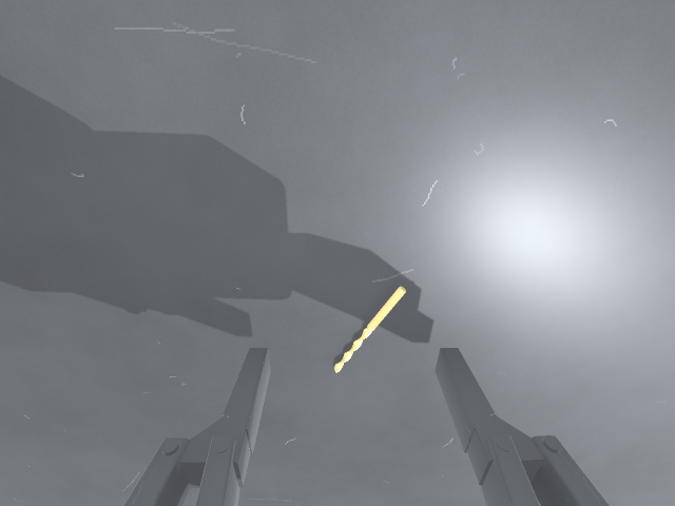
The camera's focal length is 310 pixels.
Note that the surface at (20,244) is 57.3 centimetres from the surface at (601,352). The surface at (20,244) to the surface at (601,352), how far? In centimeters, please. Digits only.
57.3
